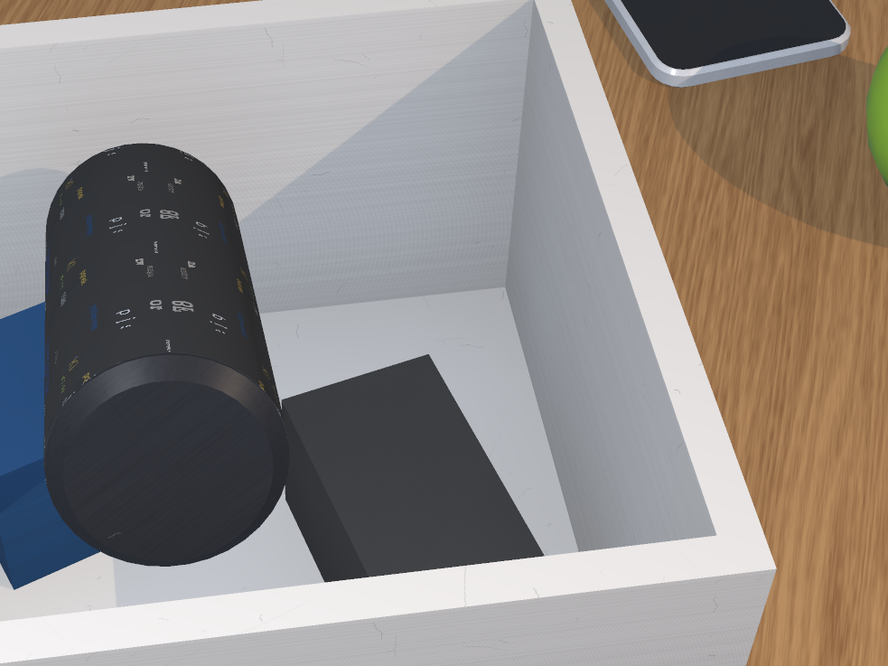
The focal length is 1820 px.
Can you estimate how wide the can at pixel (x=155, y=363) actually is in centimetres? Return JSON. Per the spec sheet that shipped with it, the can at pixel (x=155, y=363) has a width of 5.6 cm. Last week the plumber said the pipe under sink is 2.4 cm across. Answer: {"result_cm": 5.6}
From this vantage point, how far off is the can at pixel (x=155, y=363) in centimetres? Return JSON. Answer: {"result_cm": 41.2}
